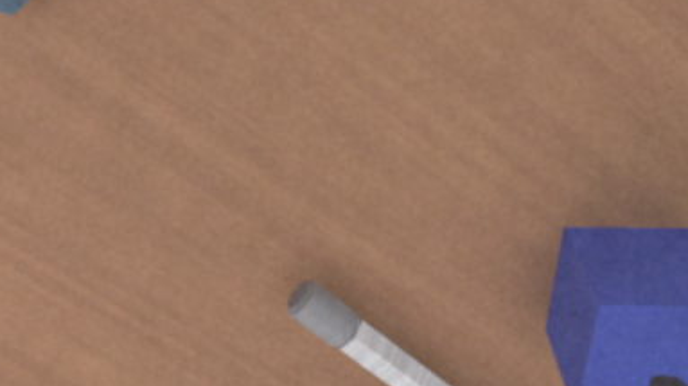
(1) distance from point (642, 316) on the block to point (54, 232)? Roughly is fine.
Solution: 10 centimeters
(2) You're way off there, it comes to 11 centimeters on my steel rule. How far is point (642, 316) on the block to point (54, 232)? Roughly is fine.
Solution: 11 centimeters
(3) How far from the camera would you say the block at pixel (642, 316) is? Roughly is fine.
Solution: 14 centimeters
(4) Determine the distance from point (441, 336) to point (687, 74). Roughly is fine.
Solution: 7 centimeters
